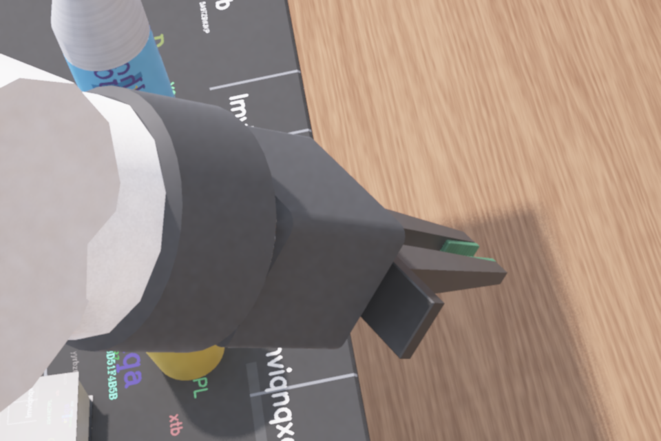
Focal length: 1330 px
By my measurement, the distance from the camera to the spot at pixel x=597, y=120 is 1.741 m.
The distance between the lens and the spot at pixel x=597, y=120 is 1.741 m.
